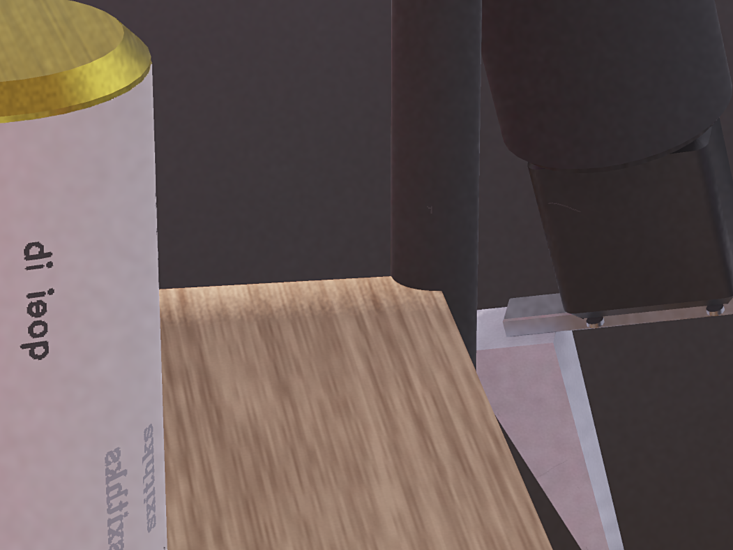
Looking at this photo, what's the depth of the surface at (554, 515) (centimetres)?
103.5 cm
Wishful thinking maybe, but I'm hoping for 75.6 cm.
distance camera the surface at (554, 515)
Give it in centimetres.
103.5 cm
